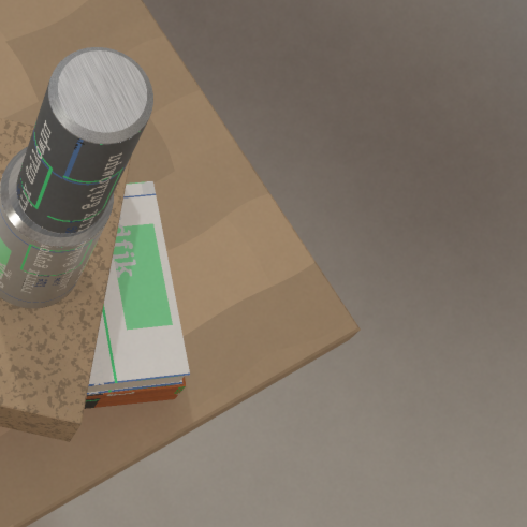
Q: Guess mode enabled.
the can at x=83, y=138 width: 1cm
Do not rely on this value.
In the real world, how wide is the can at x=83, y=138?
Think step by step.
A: Distance ~ 80.5 cm
Edge pixels: (37, 119), (127, 162)
Size in the image = sqrt((127 - 37)**2 + (162 - 119)**2) = 100 px
Focal length ~ 1590 px
True size = distance * size in the image / focal length = 80.5 * 100 / 1590 = 5.1 cm
